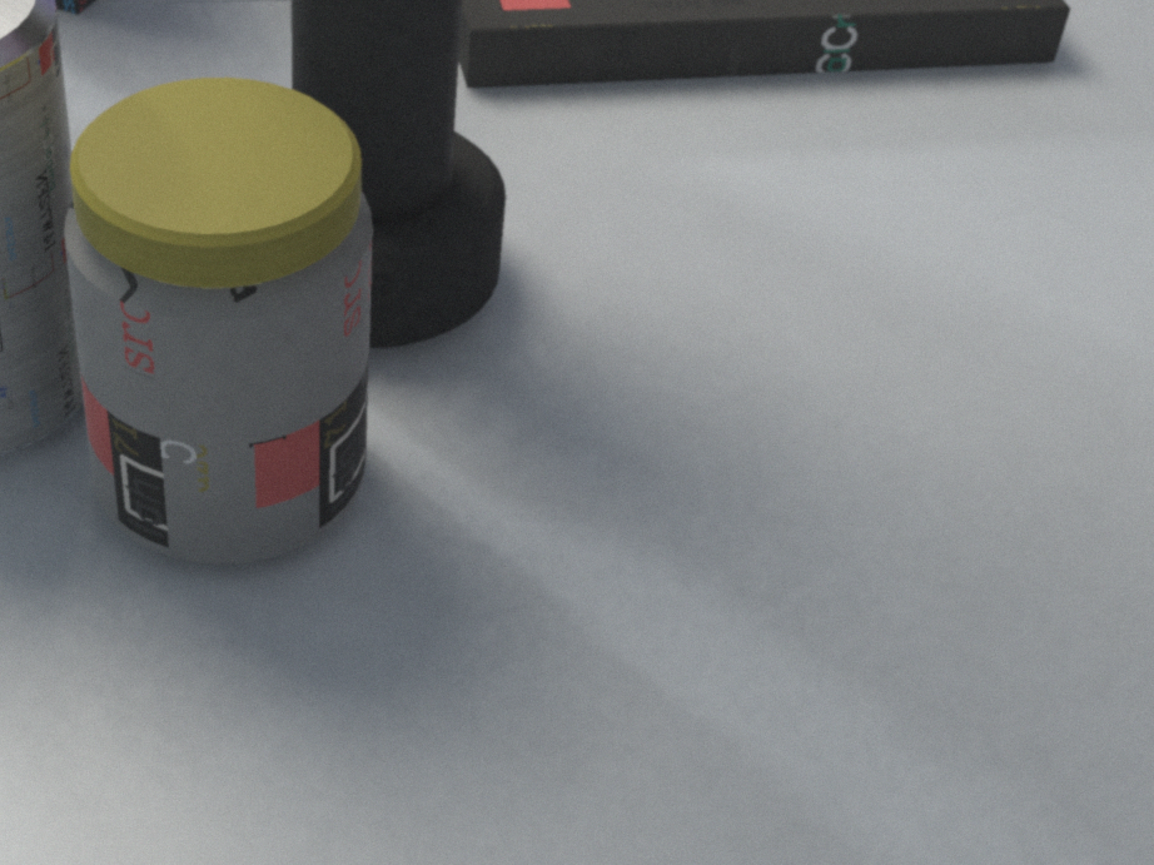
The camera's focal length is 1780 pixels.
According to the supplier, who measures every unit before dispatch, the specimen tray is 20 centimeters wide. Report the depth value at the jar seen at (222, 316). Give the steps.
Physical size ~ 6.8 cm
Endpoints: (74, 321), (368, 321)
Apparent size = 368 - 74 = 294 px
Depth = focal length * physical size / apparent size = 1780 * 6.8 / 294 = 41.2 cm
